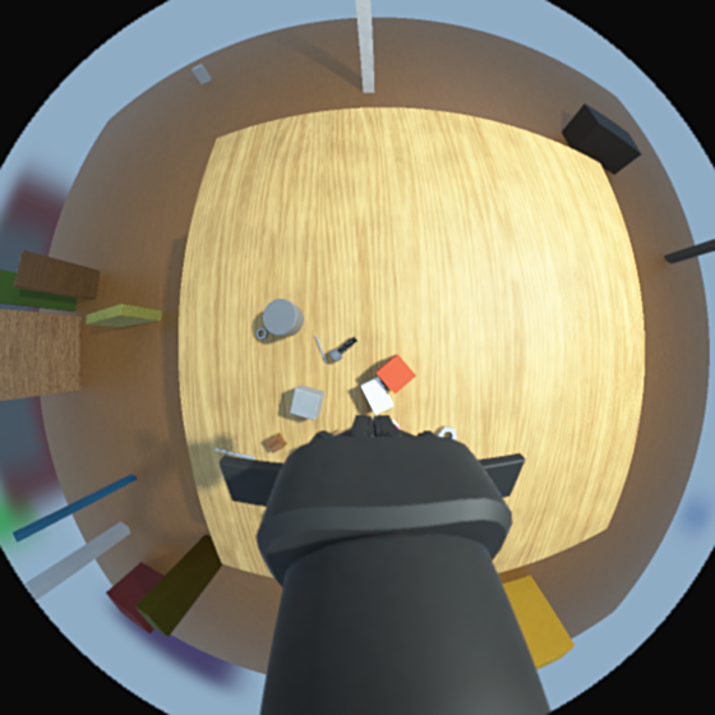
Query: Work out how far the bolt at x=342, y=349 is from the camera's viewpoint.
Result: ~34.6 cm.
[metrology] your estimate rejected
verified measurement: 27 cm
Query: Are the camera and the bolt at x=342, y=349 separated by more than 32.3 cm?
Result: No.
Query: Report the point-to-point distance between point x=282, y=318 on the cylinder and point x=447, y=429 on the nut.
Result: ~21.9 cm.
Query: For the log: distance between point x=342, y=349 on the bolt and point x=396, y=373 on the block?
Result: ~6.4 cm.
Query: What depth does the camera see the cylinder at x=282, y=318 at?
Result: ~25.5 cm.
